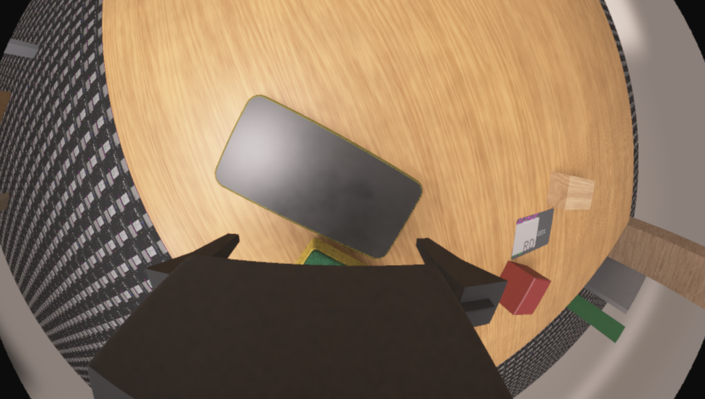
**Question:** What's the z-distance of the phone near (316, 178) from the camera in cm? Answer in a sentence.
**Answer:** Its depth is about 17.1 cm.

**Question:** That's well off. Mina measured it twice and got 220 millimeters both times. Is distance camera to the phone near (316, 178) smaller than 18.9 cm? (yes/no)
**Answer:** no

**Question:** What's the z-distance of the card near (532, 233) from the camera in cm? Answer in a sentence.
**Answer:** The camera is 30.6 cm from the card near (532, 233).

